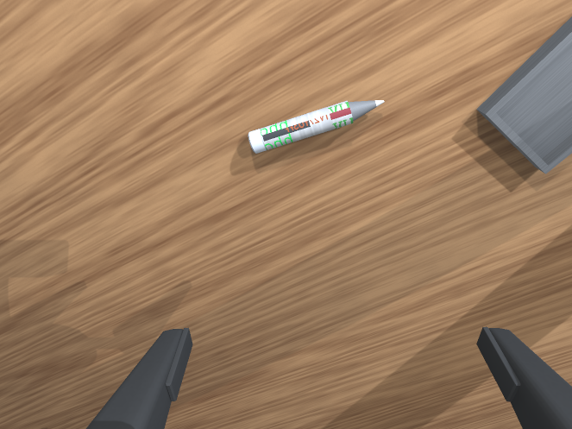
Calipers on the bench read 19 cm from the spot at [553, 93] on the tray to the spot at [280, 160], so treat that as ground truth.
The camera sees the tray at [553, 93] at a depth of 23.5 cm.
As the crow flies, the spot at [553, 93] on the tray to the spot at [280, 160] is 19 cm.
